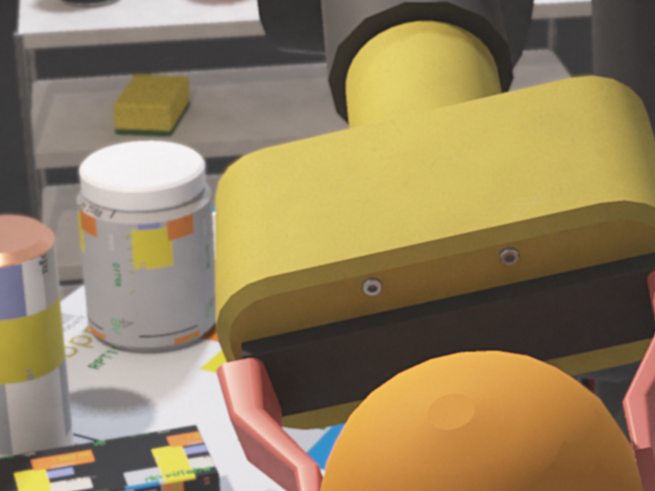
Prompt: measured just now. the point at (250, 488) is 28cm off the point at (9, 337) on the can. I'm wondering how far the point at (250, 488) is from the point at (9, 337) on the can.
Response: Straight line: 28cm.

